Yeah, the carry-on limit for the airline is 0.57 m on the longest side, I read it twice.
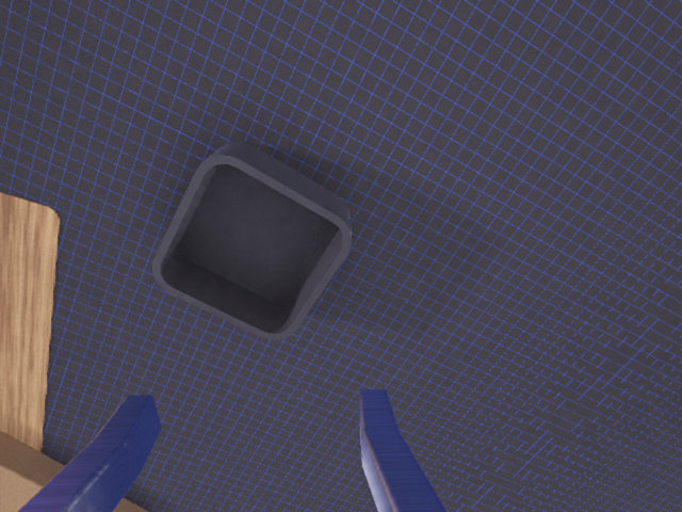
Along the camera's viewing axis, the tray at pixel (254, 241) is 0.28 m out.
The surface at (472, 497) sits 0.39 m from the camera.
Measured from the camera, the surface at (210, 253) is 0.28 m away.
